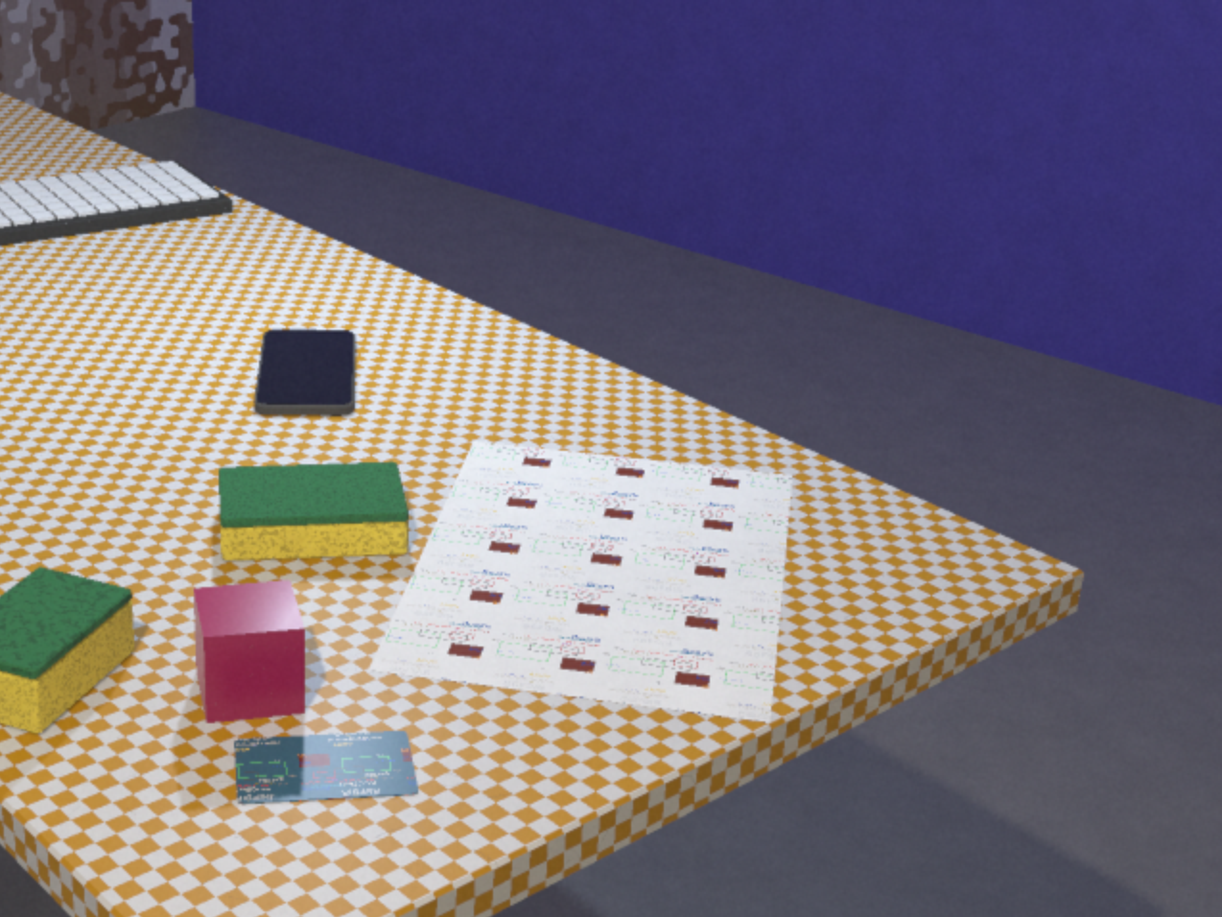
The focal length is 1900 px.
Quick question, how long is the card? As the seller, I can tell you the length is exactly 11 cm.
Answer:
11 cm
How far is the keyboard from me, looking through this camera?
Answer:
213.6 cm
